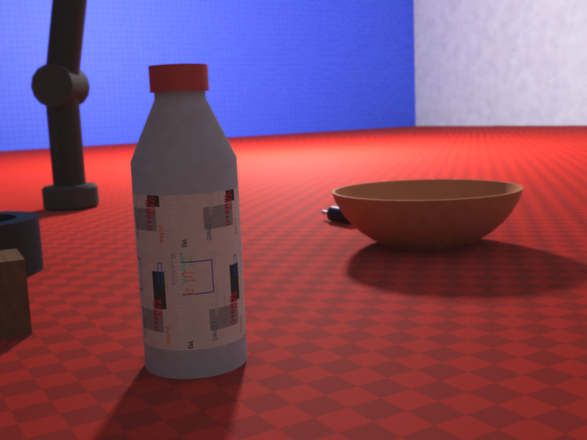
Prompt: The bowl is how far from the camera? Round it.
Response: 24 inches

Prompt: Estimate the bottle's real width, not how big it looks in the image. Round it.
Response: 2 inches

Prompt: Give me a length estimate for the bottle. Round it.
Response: 6 inches

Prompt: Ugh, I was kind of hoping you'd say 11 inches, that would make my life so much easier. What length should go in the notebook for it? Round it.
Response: 6 inches

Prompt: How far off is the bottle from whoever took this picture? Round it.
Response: 14 inches

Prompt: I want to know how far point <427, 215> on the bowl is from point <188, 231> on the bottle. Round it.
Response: 12 inches

